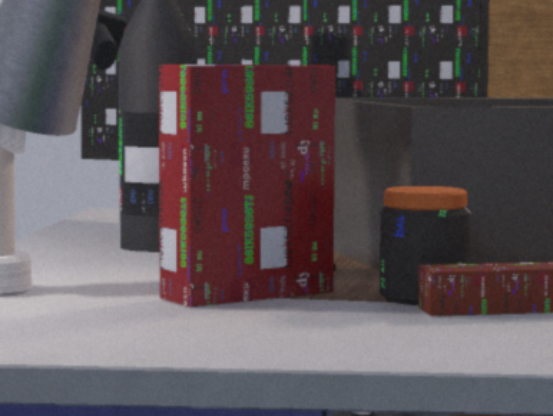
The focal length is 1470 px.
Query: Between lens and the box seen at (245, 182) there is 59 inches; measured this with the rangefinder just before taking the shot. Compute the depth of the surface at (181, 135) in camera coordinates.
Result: 58 inches
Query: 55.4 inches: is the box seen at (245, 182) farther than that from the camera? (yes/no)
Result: yes
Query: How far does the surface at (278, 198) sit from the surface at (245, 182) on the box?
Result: 1.7 inches
